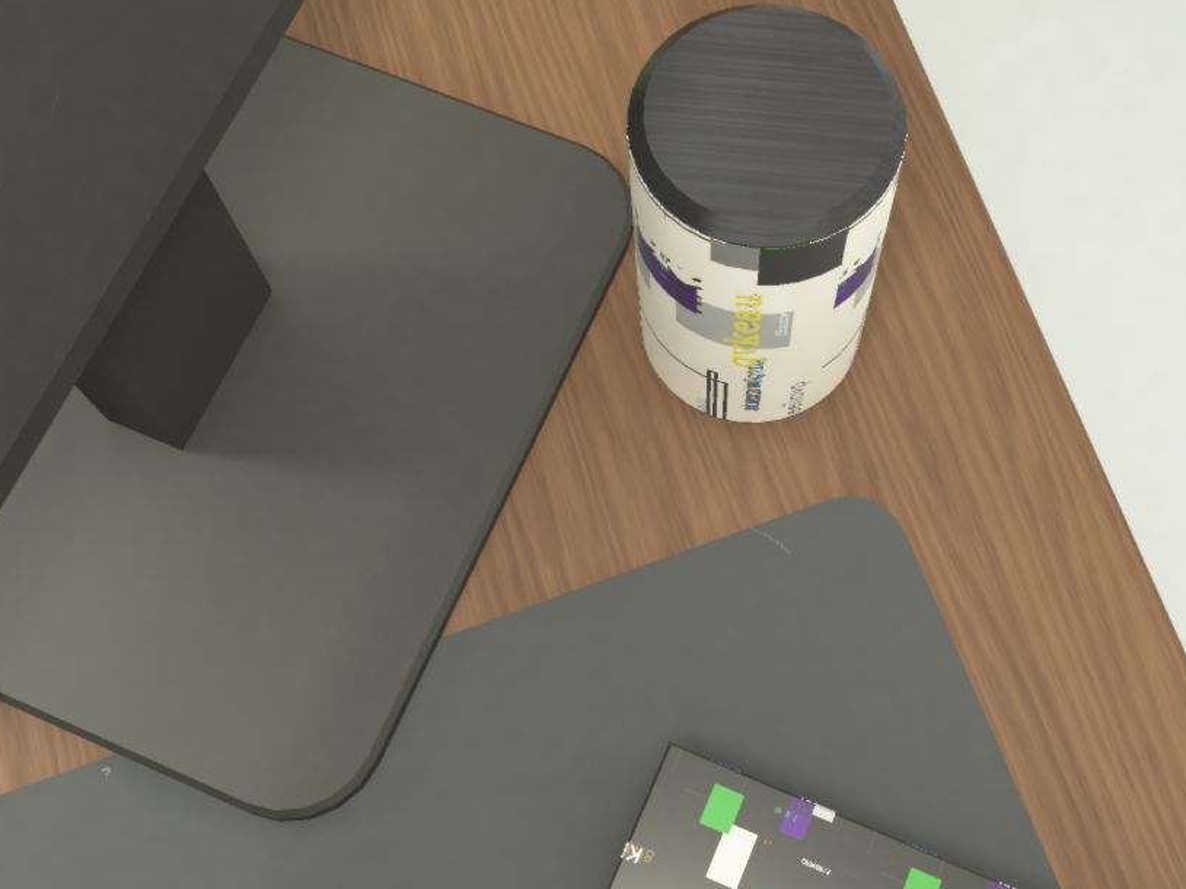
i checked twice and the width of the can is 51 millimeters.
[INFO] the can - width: 51 millimeters
